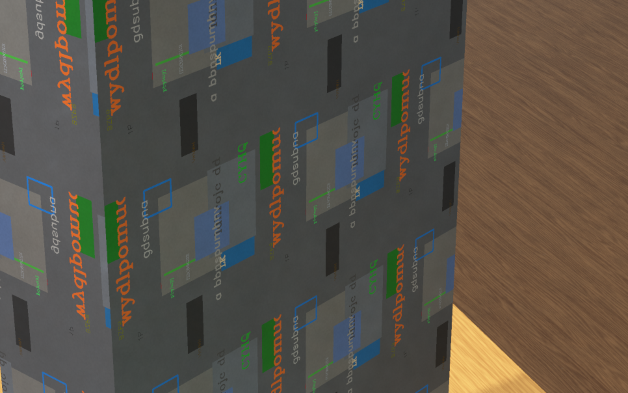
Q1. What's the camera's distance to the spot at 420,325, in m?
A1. 0.638 m

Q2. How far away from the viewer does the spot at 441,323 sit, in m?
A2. 0.65 m

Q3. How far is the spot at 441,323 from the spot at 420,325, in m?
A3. 0.015 m

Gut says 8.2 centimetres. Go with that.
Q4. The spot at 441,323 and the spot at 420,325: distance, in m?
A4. 0.015 m

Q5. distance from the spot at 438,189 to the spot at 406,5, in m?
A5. 0.084 m

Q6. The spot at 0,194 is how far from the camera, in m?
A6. 0.51 m

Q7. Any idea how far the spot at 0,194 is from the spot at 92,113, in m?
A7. 0.061 m

